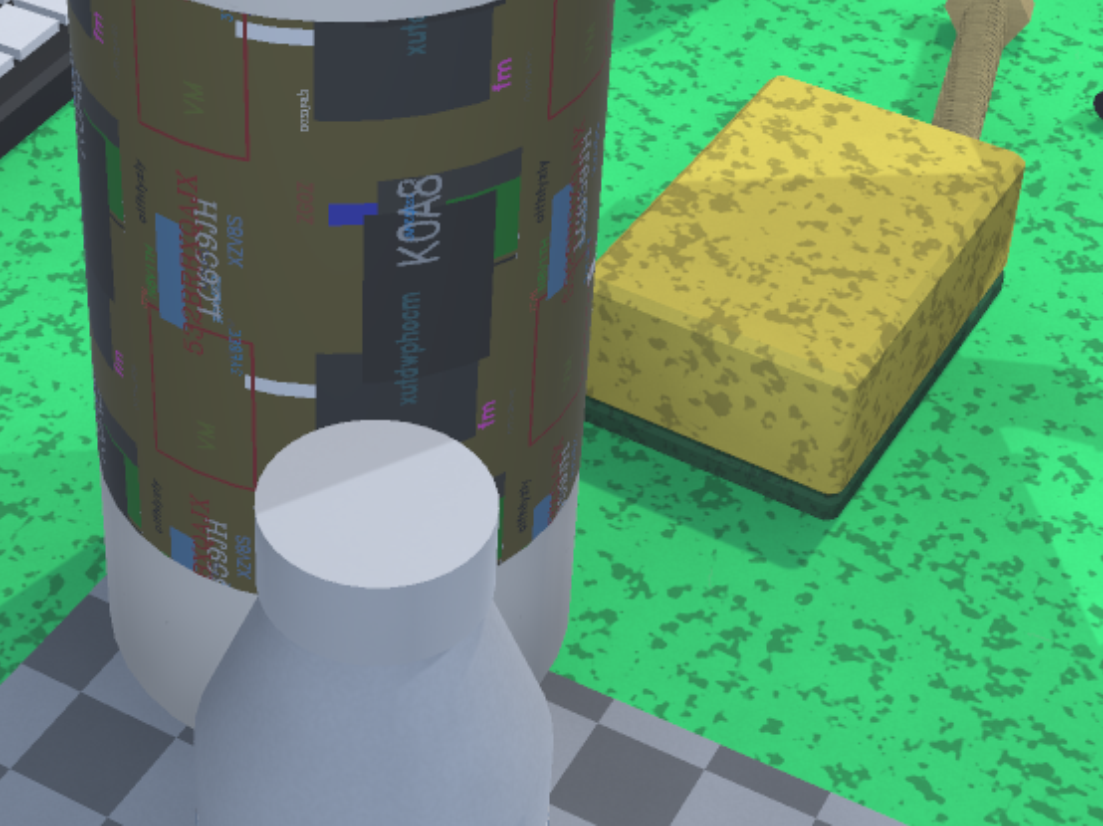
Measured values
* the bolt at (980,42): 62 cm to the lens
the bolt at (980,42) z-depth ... 62 cm
